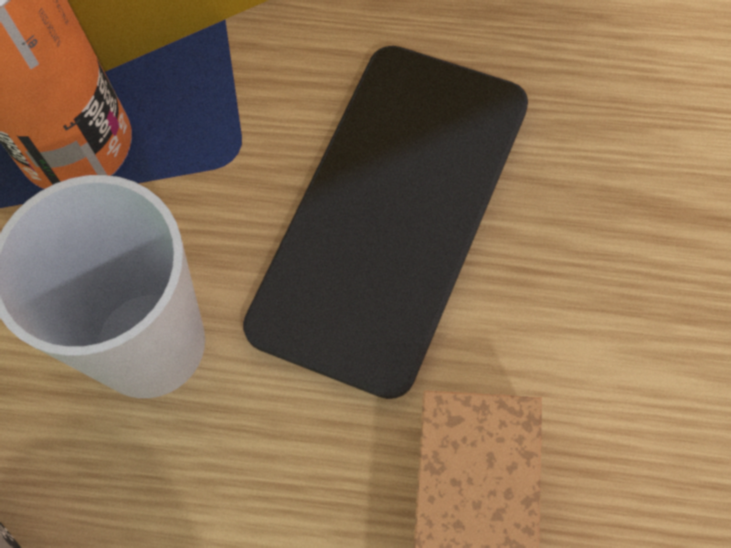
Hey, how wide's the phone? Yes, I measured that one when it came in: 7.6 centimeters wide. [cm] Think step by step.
Actual span = 7.6 cm, as given
There's nothing to calculate: the width is 7.6 cm.
